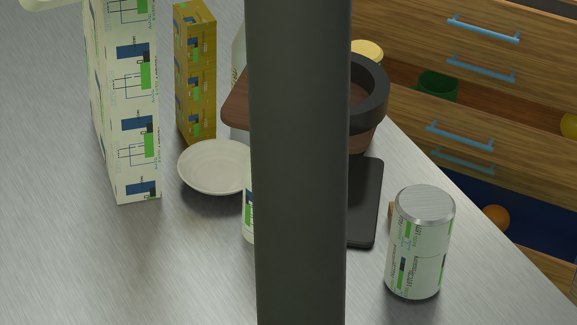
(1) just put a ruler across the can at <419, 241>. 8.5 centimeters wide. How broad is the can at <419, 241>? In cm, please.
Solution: 8.5cm.
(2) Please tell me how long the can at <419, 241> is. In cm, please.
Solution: 17.3cm.
